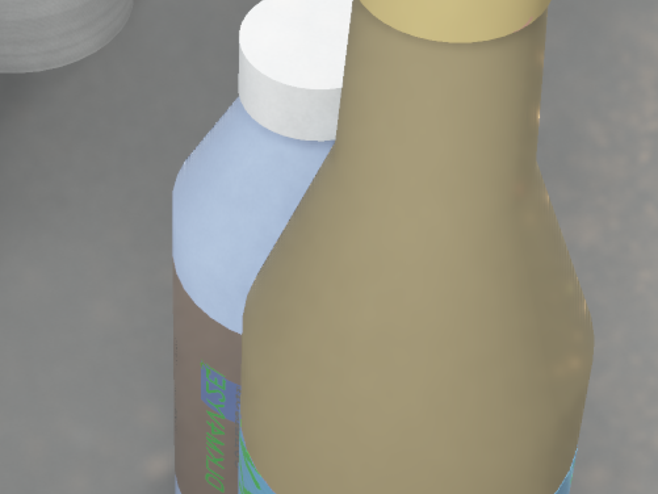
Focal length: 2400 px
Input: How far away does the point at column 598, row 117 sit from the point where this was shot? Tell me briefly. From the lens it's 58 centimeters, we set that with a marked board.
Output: Based on your figure, 58 centimeters.
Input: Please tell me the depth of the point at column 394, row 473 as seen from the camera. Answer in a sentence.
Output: The camera is 34.6 centimeters from the point at column 394, row 473.
